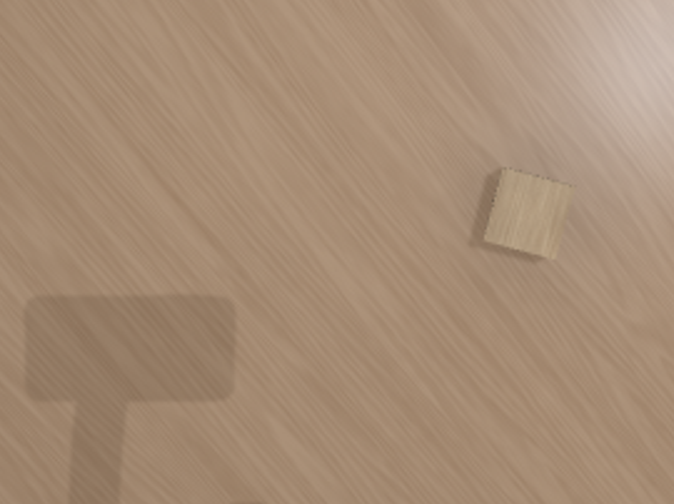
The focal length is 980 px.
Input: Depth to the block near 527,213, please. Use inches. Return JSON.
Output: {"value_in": 16.3}
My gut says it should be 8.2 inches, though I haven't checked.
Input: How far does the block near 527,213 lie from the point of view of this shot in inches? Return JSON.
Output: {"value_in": 16.3}
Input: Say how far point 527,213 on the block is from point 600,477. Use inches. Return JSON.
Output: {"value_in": 5.4}
